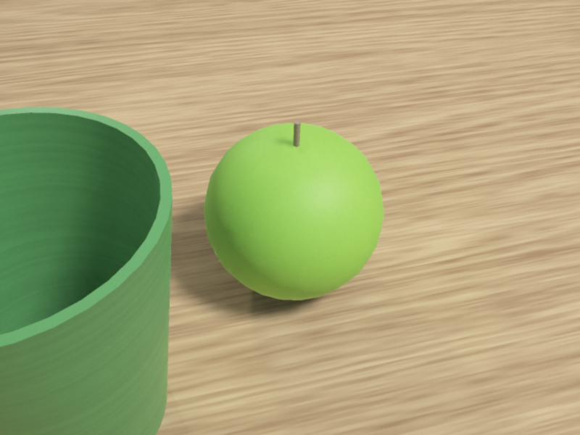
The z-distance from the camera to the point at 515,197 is 30 cm.
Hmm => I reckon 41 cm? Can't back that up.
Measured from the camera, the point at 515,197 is 30 cm away.
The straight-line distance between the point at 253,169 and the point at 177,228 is 8 cm.
